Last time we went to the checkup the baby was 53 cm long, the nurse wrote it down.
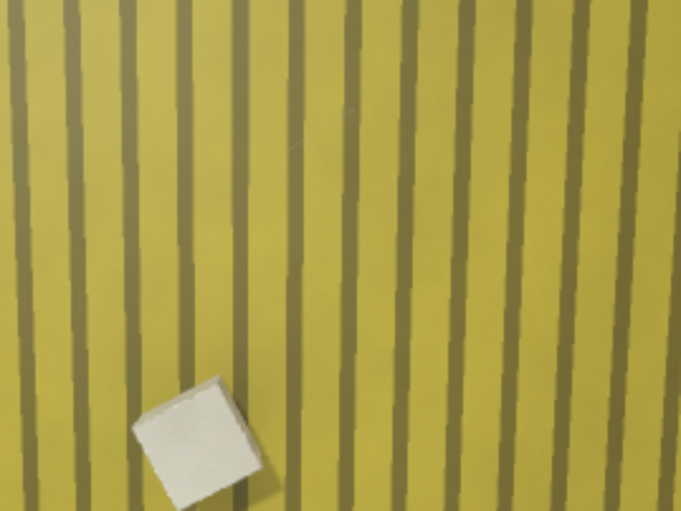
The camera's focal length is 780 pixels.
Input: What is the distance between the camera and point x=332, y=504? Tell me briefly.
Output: 27.5 cm from the camera.
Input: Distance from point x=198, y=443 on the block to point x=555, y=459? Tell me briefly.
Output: It comes to 13.1 cm.
